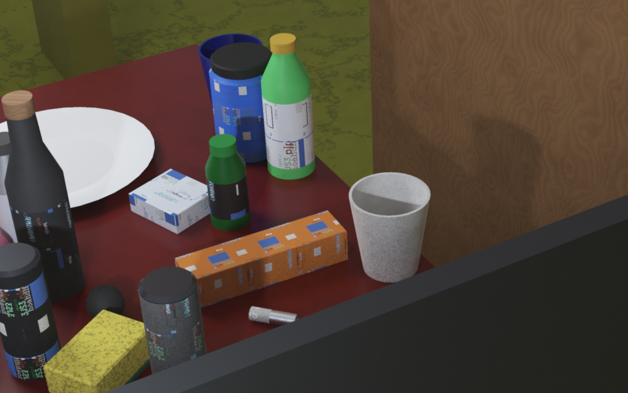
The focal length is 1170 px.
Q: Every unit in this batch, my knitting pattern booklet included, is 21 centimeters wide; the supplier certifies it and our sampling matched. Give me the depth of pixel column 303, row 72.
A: 137.4 centimeters.
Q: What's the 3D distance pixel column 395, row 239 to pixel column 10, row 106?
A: 40.7 centimeters.
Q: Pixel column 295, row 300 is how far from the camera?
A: 123.3 centimeters.
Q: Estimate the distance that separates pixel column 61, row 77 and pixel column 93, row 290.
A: 195.4 centimeters.
